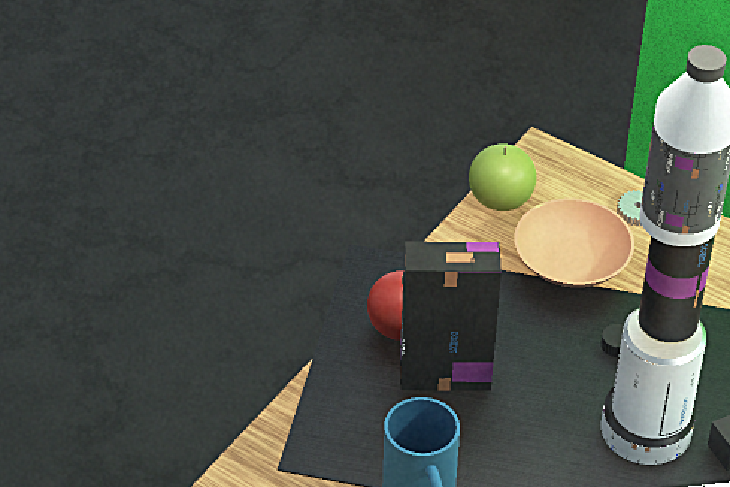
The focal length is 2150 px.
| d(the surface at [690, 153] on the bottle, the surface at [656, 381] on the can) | 0.9 feet |
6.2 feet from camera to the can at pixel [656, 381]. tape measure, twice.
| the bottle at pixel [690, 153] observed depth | 5.6 feet |
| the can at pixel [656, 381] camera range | 6.2 feet |
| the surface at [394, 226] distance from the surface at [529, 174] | 3 feet |
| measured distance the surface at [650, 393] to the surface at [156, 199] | 4.4 feet |
